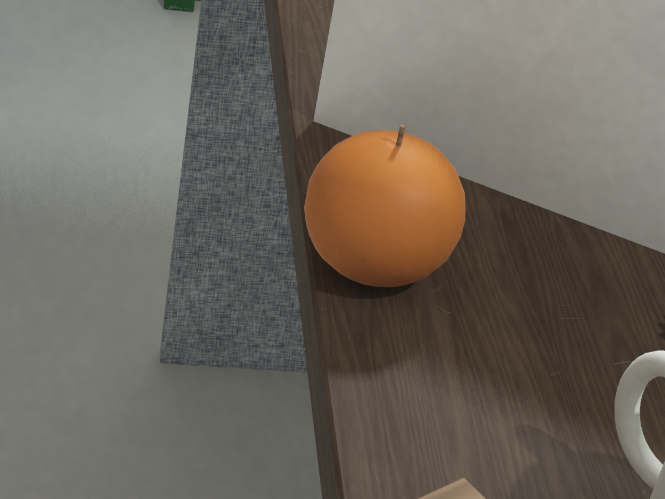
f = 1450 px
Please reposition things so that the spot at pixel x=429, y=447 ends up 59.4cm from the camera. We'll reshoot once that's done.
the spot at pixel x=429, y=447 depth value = 59.6cm
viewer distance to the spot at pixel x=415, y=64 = 75.4cm
